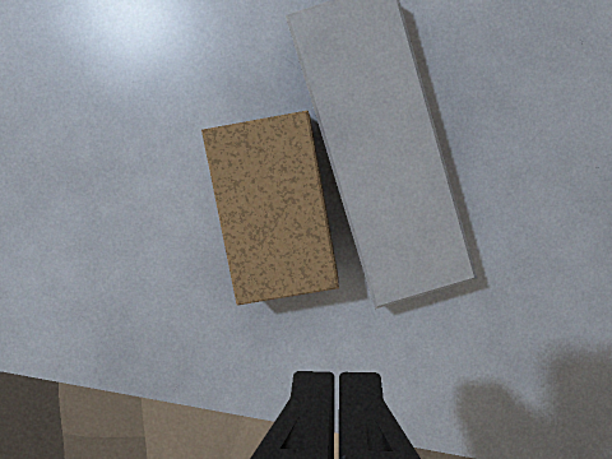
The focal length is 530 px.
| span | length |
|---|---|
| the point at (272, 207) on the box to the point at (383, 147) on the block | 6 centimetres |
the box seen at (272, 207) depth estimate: 25 centimetres
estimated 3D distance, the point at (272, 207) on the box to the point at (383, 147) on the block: 6 centimetres
